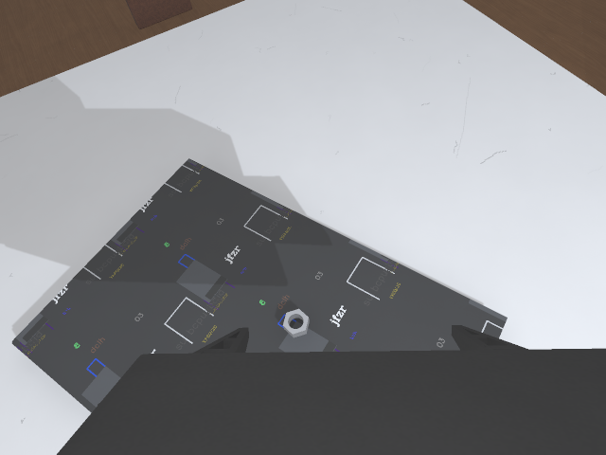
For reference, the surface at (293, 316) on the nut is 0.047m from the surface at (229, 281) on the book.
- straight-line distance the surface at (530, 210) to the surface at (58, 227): 0.328m
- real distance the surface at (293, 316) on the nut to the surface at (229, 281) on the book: 0.047m
